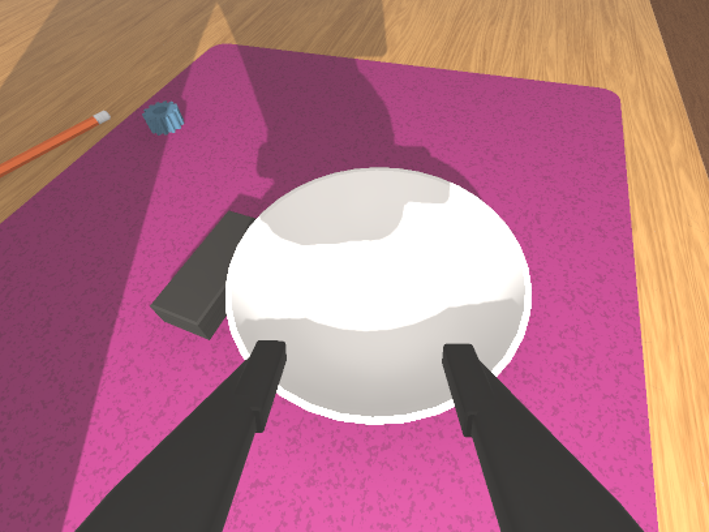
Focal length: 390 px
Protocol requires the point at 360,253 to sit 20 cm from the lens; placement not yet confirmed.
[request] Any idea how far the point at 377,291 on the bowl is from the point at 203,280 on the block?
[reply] The distance is about 10.2 cm.
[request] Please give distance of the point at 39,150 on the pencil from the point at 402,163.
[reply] About 31.6 cm apart.
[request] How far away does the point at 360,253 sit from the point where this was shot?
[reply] 25.3 cm, roughly.
